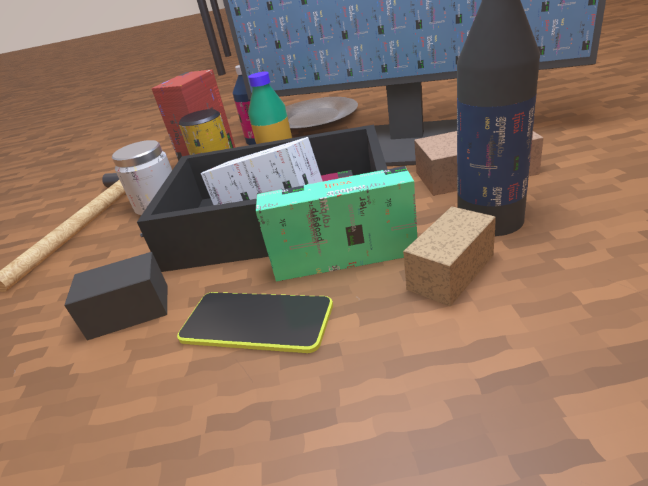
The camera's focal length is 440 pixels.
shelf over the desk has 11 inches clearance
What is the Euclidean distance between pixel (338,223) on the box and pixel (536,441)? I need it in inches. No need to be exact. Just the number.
10
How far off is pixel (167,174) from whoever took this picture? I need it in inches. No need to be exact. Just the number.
27
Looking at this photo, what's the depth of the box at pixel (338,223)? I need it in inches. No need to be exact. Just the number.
18
